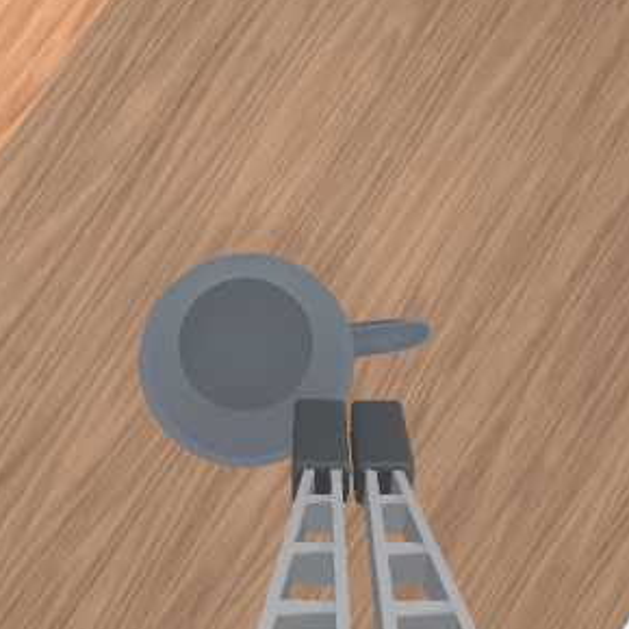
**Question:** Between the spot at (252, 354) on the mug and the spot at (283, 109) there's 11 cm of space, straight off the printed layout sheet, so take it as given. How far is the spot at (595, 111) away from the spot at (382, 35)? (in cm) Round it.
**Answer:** 11 cm

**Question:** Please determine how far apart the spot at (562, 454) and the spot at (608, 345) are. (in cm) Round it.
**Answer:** 6 cm

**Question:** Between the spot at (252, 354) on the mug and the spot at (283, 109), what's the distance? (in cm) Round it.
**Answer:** 11 cm

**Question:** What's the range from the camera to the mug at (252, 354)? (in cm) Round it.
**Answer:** 26 cm

